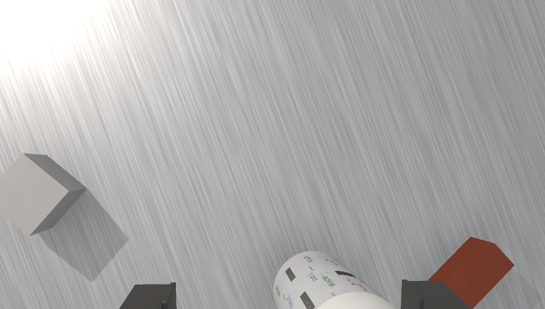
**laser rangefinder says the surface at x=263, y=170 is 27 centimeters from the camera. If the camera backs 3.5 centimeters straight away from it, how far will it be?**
30.5 centimeters

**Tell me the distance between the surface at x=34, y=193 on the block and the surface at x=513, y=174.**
29.1 centimeters

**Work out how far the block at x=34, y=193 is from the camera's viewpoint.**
22.5 centimeters

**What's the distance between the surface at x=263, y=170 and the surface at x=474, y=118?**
14.3 centimeters

